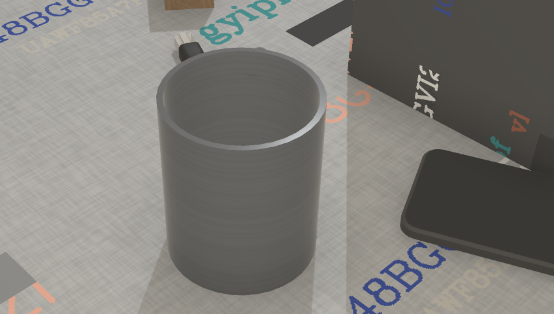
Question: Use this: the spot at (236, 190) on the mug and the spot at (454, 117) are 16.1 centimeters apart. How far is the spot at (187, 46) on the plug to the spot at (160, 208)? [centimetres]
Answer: 11.6

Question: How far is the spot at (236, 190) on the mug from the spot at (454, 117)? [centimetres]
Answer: 16.1

